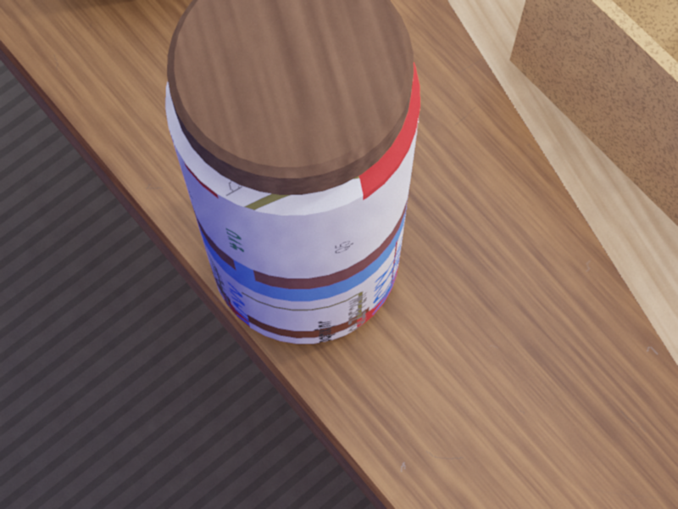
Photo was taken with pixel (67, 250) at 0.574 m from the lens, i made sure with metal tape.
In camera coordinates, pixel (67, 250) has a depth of 0.574 m.
